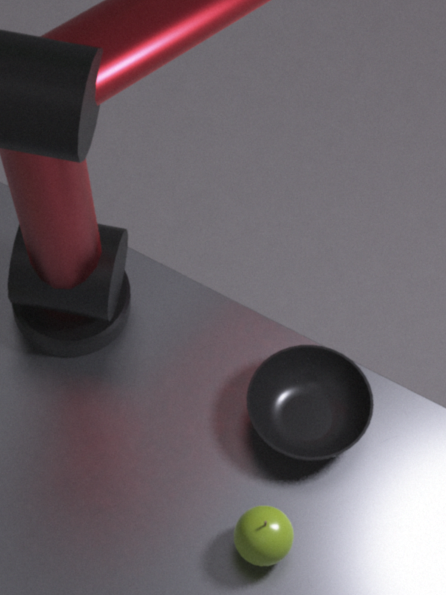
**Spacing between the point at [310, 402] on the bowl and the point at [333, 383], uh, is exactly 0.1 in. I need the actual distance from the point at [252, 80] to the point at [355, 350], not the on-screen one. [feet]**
Approximately 1.7 ft

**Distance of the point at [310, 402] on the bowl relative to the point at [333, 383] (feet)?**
It looks closer to 0.1 ft, so I'd double-check that 0.1 in.

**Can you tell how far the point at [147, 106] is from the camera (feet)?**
Approximately 10.4 ft

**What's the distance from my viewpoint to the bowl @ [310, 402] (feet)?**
Approximately 6.9 ft

